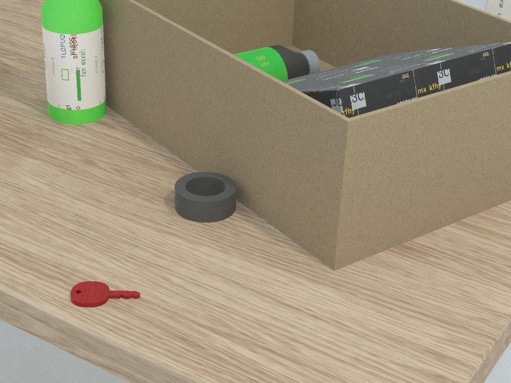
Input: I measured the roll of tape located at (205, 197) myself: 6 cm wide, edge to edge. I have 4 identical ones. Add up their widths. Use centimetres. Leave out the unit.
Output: 24
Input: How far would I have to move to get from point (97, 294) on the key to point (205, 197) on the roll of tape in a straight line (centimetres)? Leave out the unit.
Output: 16.6
